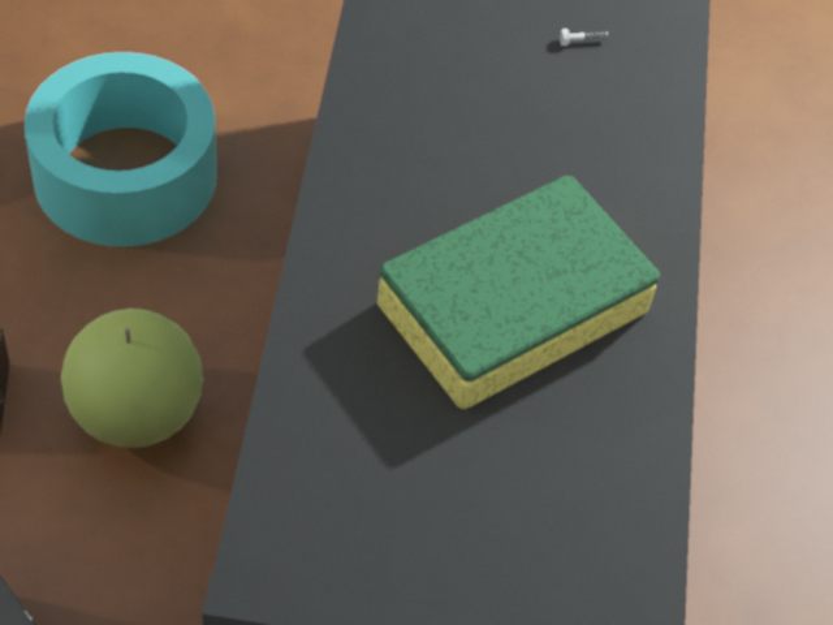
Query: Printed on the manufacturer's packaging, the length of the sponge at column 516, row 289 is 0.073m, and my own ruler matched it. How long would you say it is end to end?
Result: 0.073m
